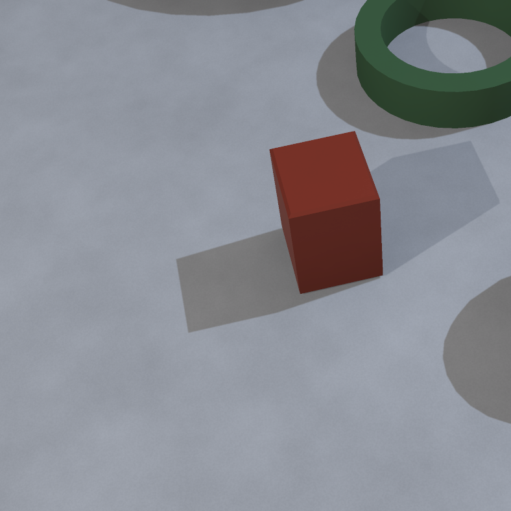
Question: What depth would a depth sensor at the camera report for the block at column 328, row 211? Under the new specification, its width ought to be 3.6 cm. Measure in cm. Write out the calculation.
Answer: Real span ≈ 4.1 cm
Endpoints: (281, 222), (379, 200)
Span in pixels = √((379 − 281)² + (222 − 200)²) = 100 px
Focal length ≈ 950 px
Distance = focal length × real span / span in pixels = 950 × 4.1 / 100 = 38.9 cm
